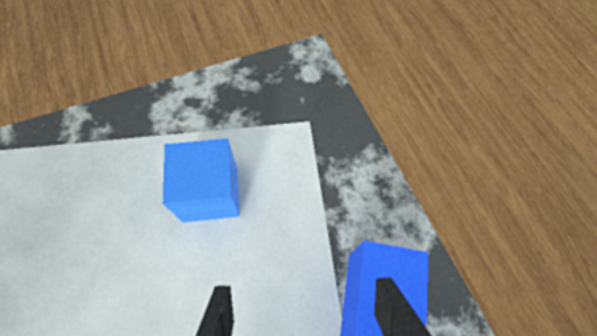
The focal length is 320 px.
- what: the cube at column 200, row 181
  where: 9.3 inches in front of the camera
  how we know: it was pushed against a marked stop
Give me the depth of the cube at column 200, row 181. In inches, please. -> 9.3 inches.
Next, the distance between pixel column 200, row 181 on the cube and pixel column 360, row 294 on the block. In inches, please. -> 5.4 inches.
